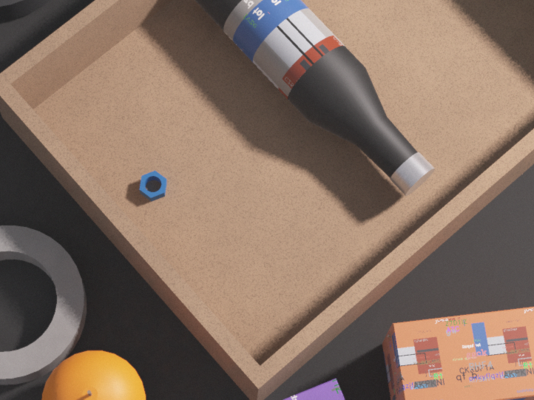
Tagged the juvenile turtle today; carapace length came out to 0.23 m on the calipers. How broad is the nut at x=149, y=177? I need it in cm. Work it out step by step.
Distance from the camera: about 115.1 cm
Endpoints: (141, 184), (165, 188)
Span in pixels = sqrt((165 - 141)^2 + (188 - 184)^2) = 24 px
Focal length: about 1510 px
Real span = distance from the camera * span in pixels / focal length = 115.1 * 24 / 1510 = 1.8 cm
